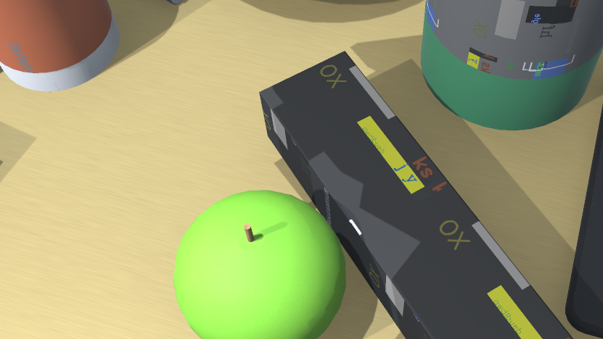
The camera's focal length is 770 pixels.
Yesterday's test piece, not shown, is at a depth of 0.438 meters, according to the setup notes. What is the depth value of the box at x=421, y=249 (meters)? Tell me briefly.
Close to 0.306 meters.
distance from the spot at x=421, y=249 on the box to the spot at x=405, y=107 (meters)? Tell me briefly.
Estimated: 0.105 meters.
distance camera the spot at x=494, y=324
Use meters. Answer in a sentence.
It's 0.287 meters away.
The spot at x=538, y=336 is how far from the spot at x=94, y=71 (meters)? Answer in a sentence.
It comes to 0.26 meters.
